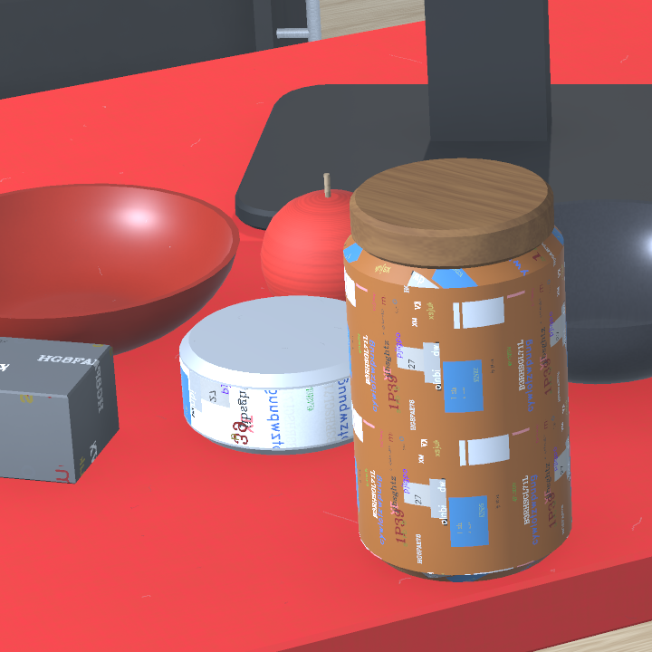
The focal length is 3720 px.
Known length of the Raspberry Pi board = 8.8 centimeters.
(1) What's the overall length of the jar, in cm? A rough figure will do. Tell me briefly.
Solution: About 15 centimeters, I think.
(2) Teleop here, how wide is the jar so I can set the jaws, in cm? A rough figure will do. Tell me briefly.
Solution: 8 centimeters wide.
